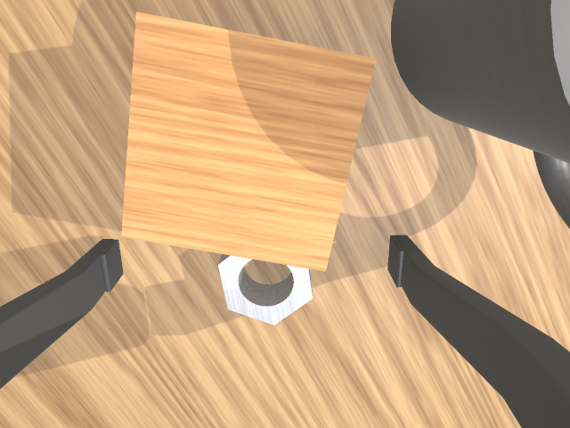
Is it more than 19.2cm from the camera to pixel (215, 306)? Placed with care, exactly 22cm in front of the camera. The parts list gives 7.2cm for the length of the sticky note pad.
Yes
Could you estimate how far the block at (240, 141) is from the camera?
~12.8cm
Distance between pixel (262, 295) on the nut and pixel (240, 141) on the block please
~9.7cm
